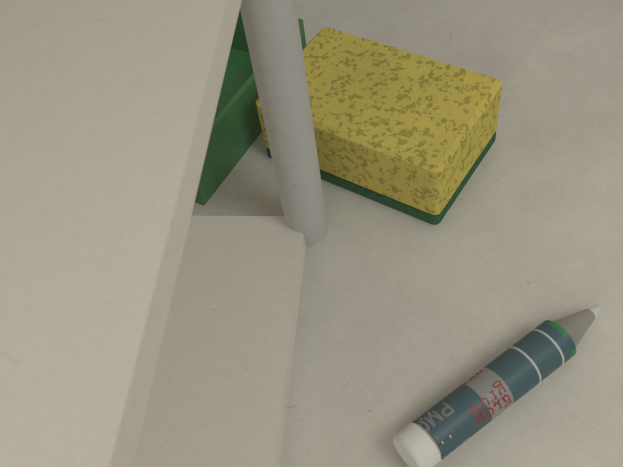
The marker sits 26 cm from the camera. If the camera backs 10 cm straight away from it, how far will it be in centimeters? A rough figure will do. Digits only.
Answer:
36
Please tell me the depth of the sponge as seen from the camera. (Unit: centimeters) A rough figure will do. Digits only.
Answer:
31
